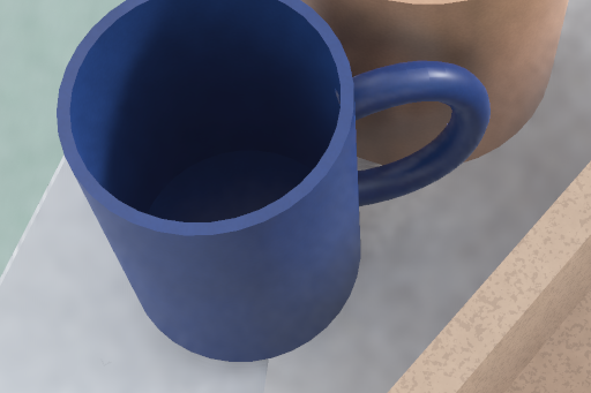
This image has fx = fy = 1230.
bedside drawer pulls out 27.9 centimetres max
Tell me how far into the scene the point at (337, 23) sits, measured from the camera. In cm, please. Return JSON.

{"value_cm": 30.7}

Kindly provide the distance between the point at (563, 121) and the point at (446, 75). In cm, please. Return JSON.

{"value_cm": 9.1}

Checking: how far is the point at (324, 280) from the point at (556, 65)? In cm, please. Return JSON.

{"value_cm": 11.4}

